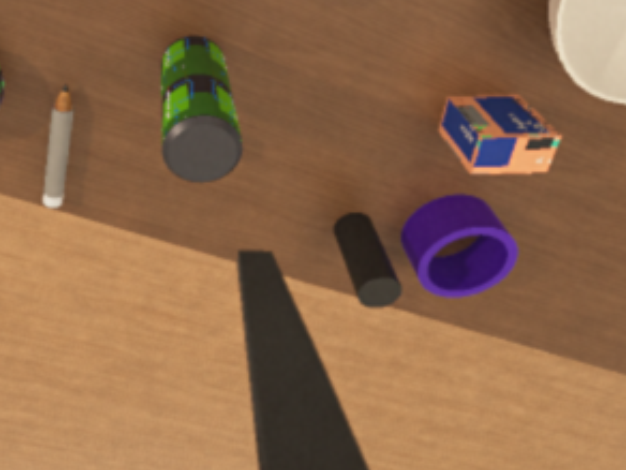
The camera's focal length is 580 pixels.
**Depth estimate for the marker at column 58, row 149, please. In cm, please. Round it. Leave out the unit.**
47

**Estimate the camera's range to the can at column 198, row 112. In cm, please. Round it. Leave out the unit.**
36

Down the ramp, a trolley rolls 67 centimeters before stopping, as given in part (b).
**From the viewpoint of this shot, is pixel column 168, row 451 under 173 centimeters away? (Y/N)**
N

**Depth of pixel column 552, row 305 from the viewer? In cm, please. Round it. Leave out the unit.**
77

